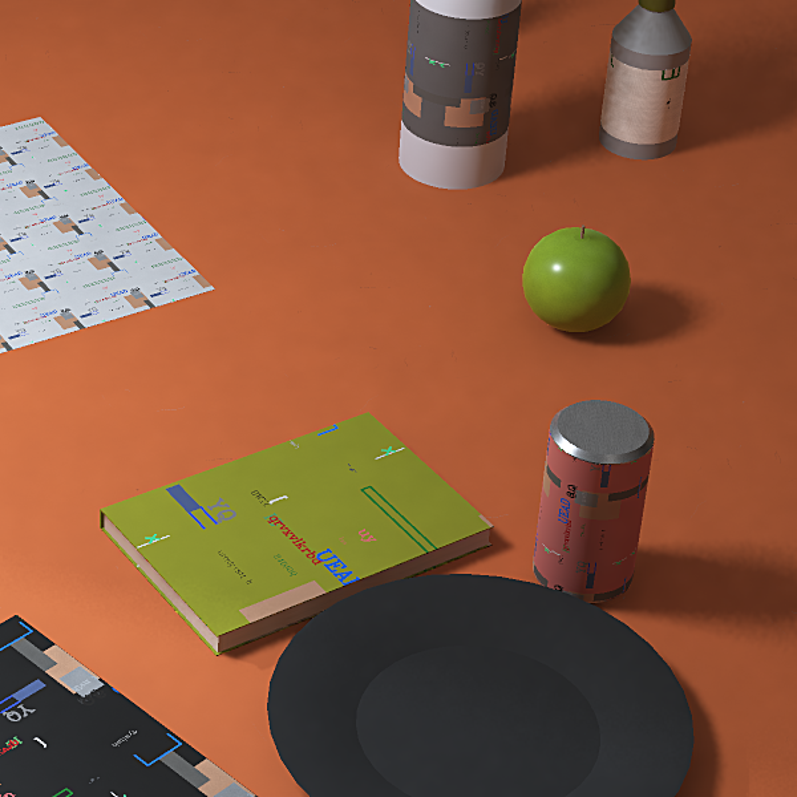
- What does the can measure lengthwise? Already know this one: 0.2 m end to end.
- 0.2 m, as you mentioned.
